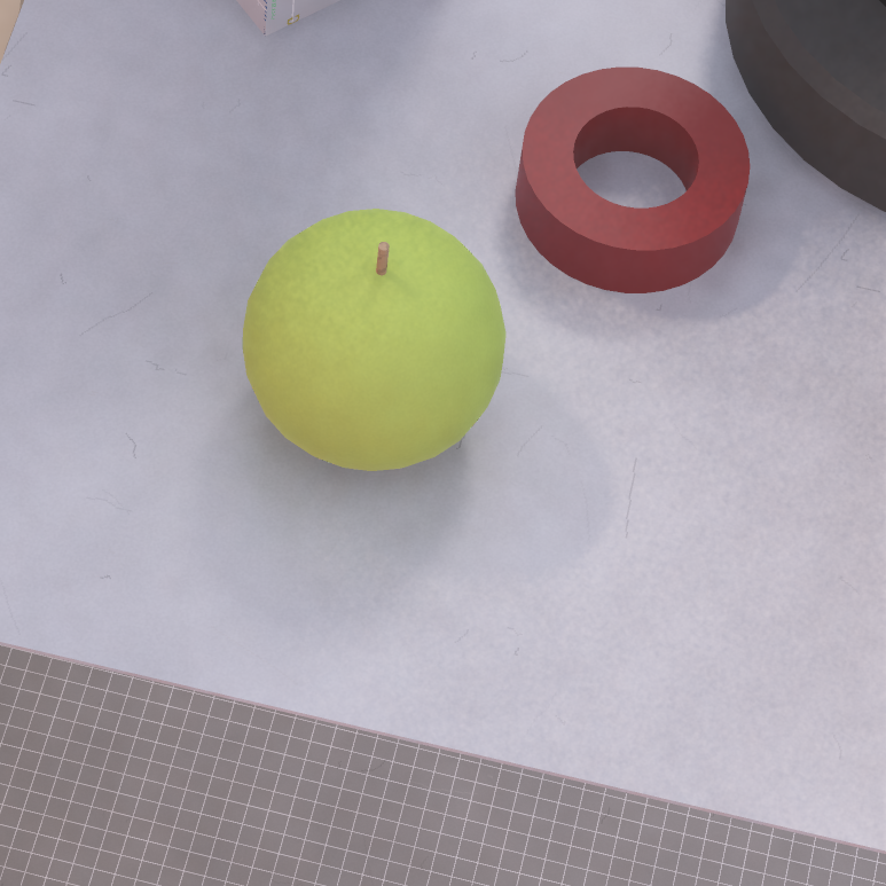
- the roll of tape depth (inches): 33.7
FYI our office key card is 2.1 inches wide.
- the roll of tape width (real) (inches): 2.2
